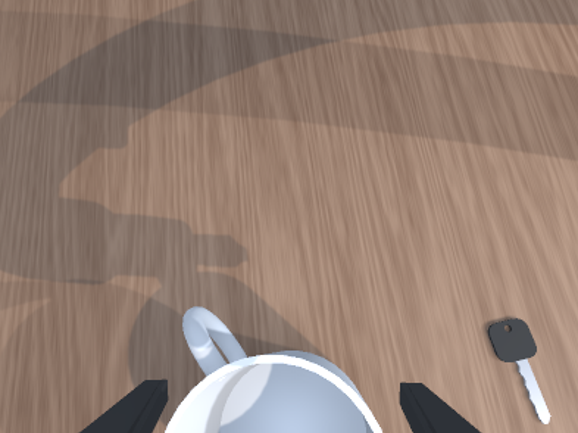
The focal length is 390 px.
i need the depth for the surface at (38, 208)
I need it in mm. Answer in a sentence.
Along the camera's viewing axis, the surface at (38, 208) is 285 mm out.
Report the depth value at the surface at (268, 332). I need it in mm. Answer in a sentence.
Relative to the camera, the surface at (268, 332) sits at a depth of 242 mm.
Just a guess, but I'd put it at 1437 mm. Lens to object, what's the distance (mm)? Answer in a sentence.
The depth of the surface at (268, 332) is 242 mm.
